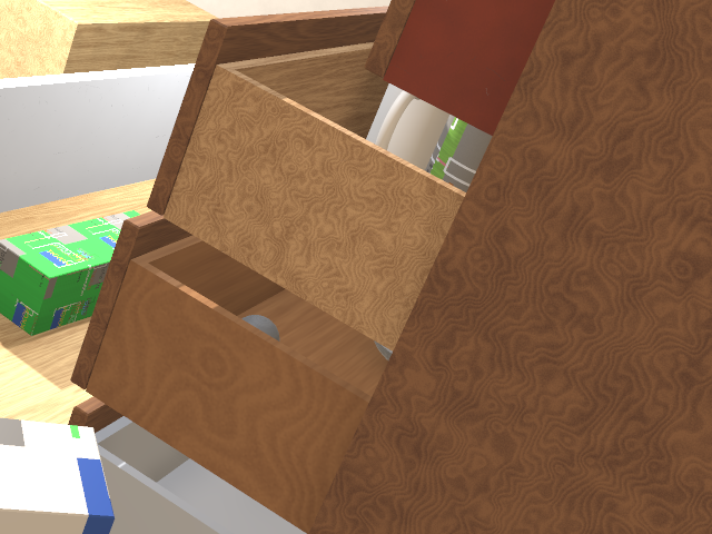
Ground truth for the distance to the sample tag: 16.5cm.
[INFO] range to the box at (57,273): 104.8cm
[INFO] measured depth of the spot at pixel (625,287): 57.2cm
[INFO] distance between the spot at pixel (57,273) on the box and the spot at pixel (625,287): 62.8cm
